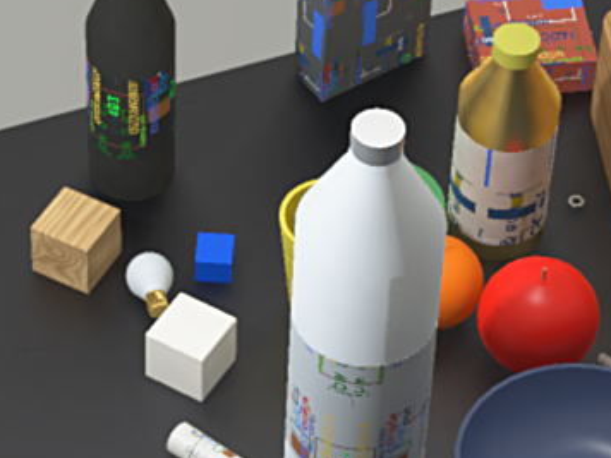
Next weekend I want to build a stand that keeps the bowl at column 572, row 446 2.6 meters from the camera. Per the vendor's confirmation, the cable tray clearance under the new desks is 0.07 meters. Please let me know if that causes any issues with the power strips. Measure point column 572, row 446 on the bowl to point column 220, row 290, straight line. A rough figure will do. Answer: About 0.3 meters.
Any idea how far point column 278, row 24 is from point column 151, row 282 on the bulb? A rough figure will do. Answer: About 1.1 meters.
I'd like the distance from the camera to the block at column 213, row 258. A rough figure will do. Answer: About 2.1 meters.
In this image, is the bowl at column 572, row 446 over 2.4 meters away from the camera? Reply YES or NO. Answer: NO.
